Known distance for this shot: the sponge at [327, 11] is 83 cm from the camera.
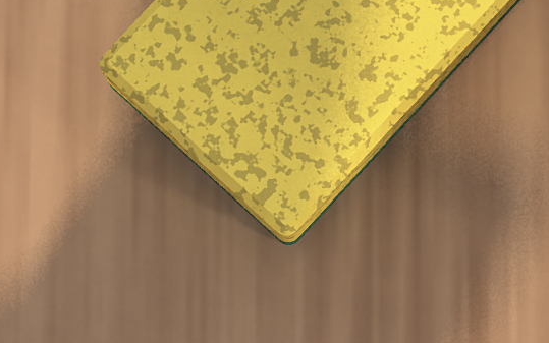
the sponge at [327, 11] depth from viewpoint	83 cm.
